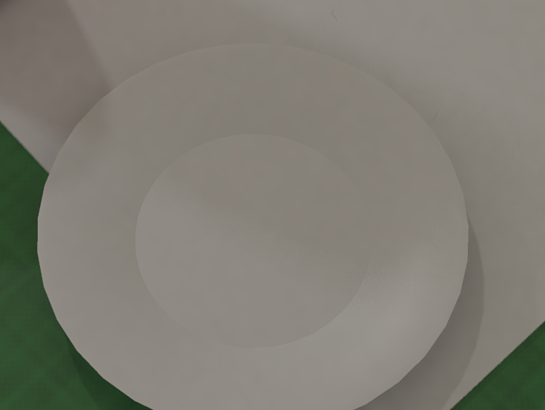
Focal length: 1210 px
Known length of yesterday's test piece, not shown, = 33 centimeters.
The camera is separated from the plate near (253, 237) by 46 centimeters.
